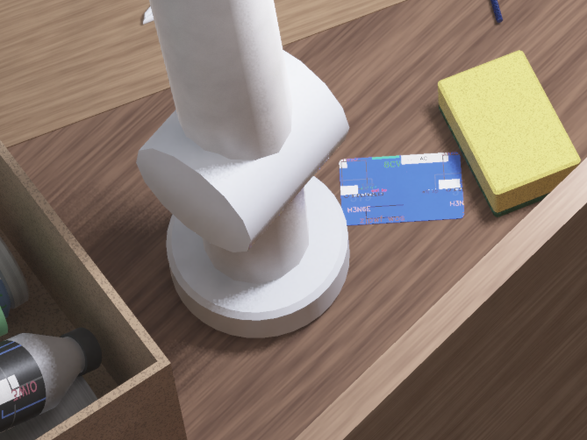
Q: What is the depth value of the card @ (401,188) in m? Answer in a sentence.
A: The scene depth at the card @ (401,188) is 2.19 m.
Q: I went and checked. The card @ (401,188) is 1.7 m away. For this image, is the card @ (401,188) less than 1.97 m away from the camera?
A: yes
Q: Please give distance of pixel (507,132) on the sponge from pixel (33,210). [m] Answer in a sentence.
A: A straight line from pixel (507,132) on the sponge to pixel (33,210) would be 0.27 m long.
